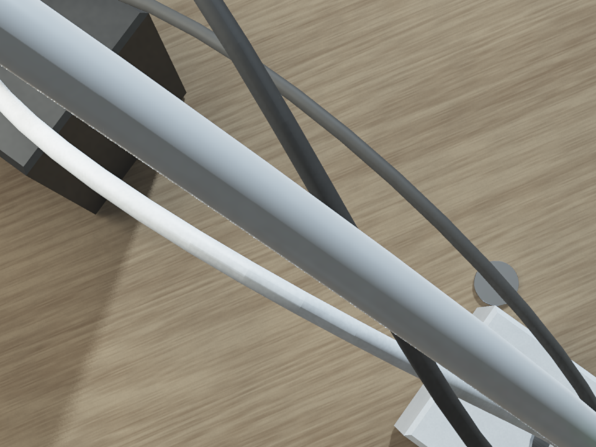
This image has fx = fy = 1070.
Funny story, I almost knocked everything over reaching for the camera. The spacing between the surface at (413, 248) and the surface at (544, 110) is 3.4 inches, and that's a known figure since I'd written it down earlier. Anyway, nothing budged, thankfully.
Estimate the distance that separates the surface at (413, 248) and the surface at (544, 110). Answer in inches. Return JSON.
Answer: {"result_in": 3.4}
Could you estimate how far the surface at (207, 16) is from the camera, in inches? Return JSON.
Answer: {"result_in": 7.6}
